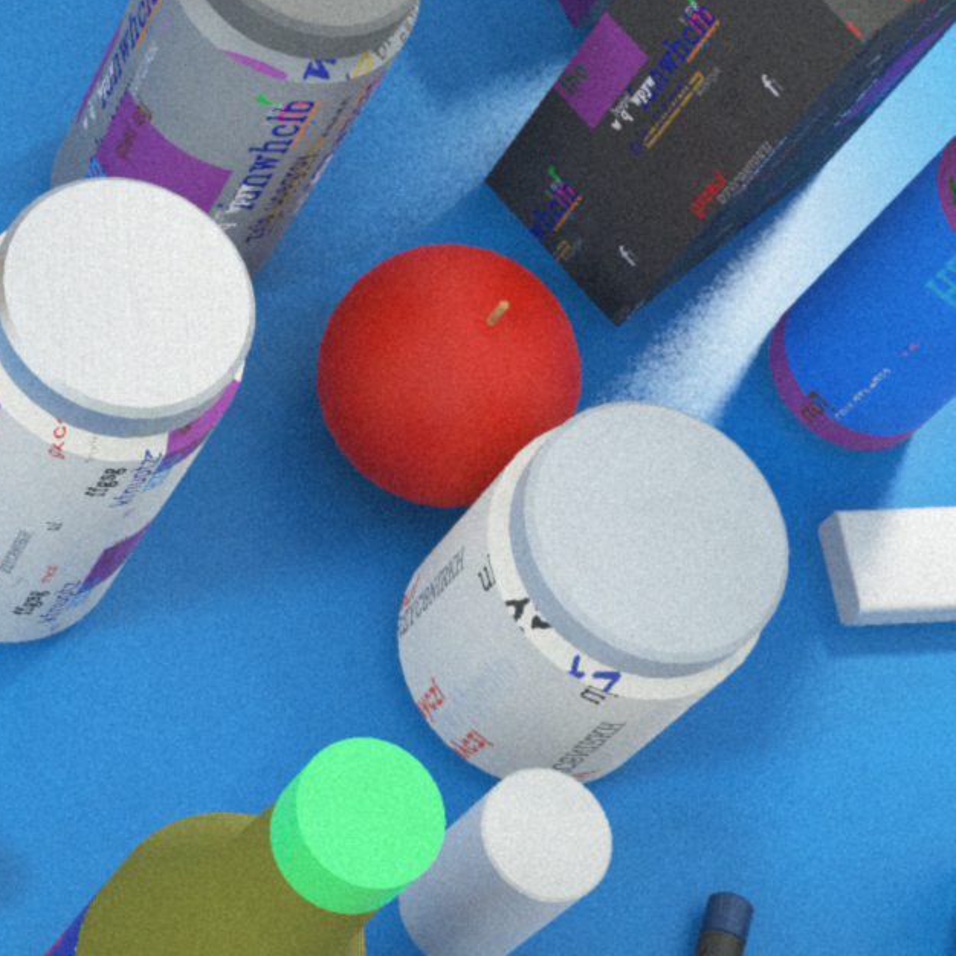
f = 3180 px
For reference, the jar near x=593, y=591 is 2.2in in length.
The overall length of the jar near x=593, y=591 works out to 2.2in.
